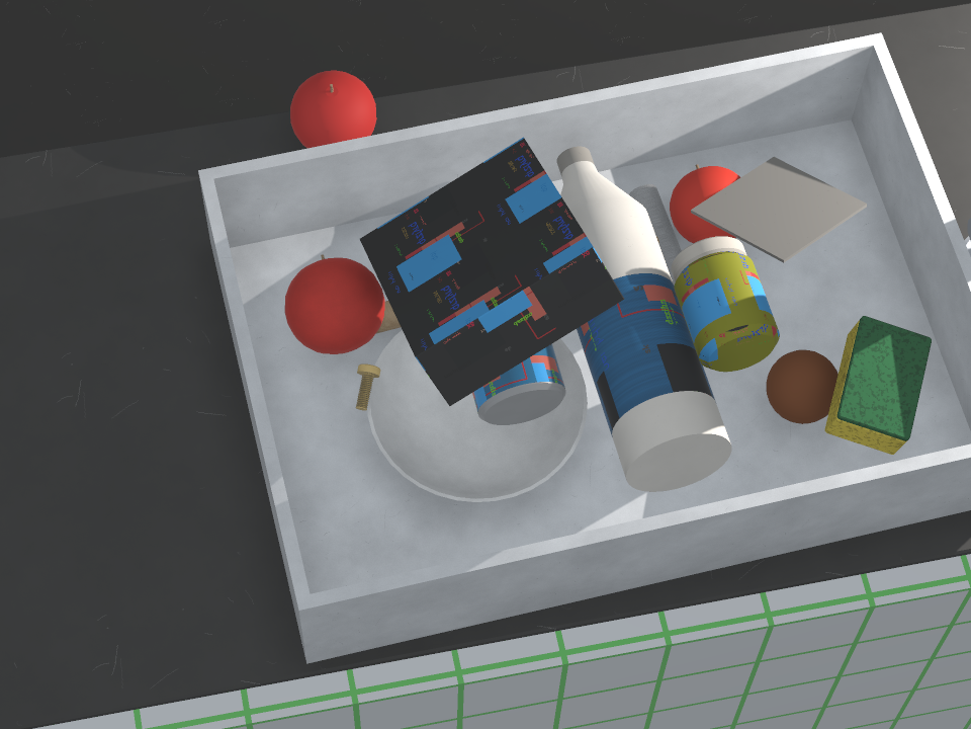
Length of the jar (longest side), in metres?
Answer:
around 0.11 metres
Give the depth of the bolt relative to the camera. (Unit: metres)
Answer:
around 1.88 metres
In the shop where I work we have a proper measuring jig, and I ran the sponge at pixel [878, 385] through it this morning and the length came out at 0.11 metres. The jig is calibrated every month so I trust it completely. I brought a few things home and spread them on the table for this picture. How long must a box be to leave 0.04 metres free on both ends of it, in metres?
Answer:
0.19 metres
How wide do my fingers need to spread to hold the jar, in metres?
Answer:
around 0.07 metres
